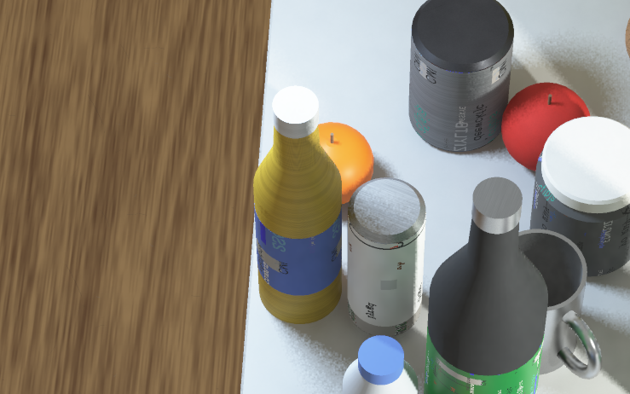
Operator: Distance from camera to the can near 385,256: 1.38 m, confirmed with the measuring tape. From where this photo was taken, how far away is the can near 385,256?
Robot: 1.38 m
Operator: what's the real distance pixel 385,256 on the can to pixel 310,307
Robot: 0.08 m
